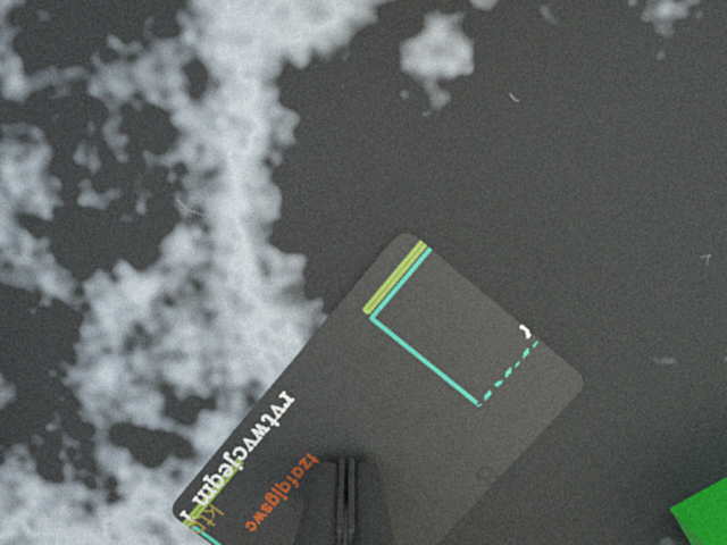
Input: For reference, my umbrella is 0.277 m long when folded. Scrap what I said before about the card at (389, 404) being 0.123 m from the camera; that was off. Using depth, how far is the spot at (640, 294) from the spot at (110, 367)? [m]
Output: The distance is about 0.118 m.
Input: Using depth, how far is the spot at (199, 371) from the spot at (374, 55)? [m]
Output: It's about 0.078 m.
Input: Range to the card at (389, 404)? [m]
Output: Somewhere near 0.104 m.
